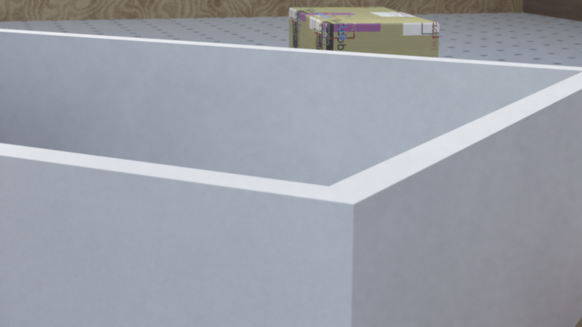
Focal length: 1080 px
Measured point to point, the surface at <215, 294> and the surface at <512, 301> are 0.1 m apart.
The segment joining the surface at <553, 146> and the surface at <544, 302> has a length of 0.04 m.
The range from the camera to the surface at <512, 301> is 0.26 m.
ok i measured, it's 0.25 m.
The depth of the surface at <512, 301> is 0.25 m.
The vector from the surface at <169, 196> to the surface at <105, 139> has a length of 0.24 m.
